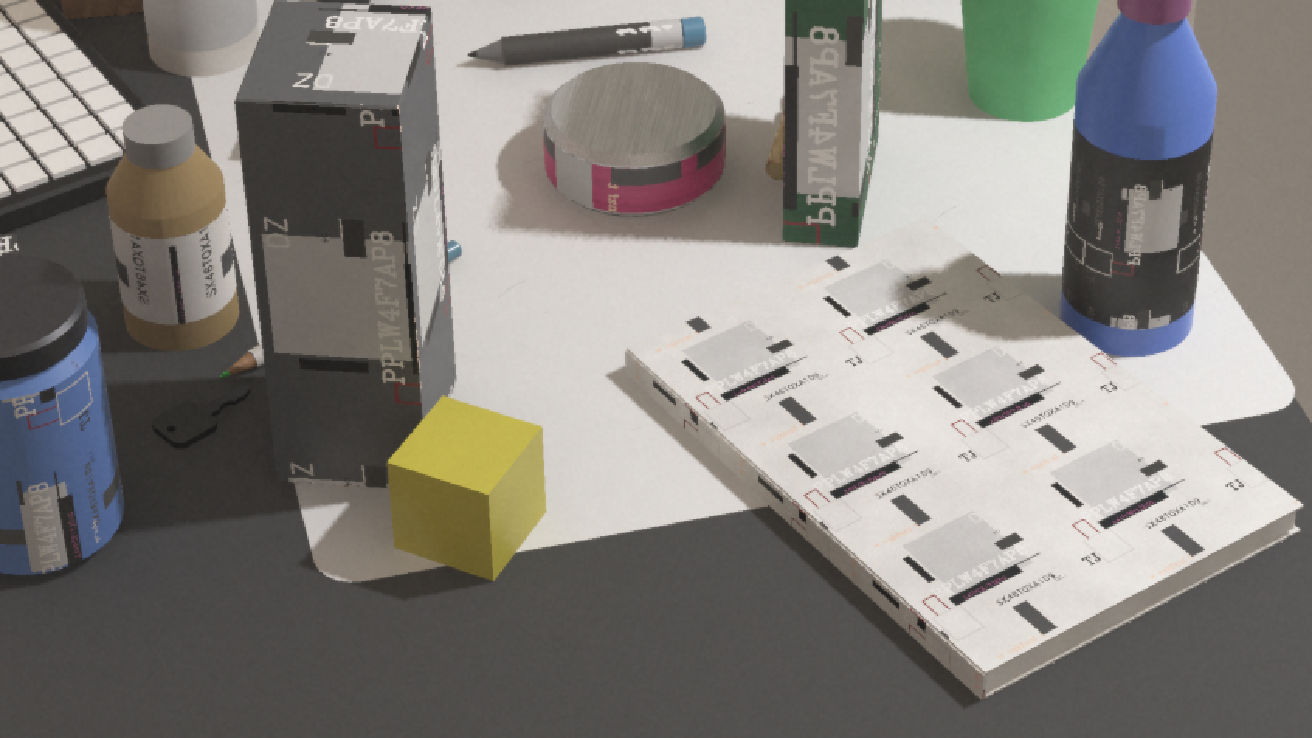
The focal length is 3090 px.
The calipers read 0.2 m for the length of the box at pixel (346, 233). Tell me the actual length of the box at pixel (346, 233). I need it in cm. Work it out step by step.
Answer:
Physical span ≈ 20.0 cm (as stated)
There's nothing to calculate: the length is 20.0 cm.
